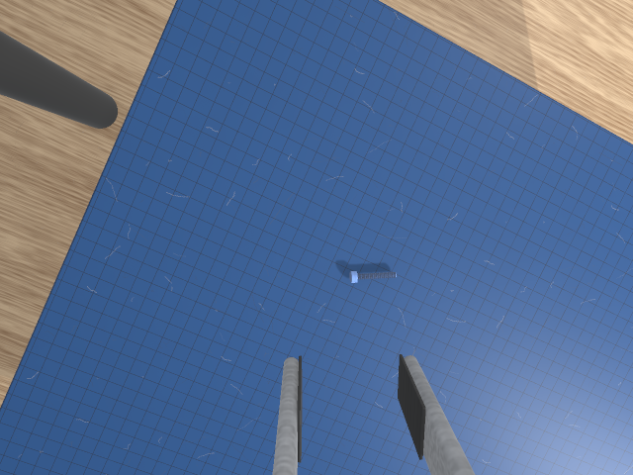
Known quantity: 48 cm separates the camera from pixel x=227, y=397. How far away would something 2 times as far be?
96 cm

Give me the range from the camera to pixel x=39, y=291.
approximately 124.7 cm

